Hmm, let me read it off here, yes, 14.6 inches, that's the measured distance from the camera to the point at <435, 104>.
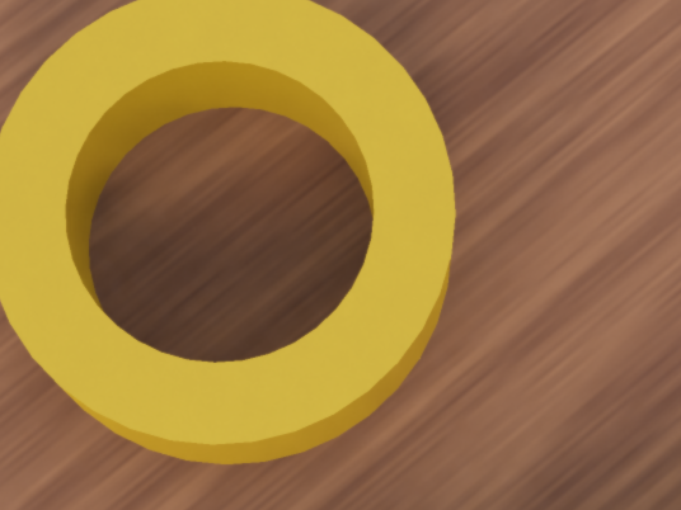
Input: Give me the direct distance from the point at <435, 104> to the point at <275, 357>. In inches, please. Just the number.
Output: 2.2
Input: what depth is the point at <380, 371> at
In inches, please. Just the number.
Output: 13.2
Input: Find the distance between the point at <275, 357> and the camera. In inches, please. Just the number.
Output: 13.3
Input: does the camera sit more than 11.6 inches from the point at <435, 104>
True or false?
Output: True
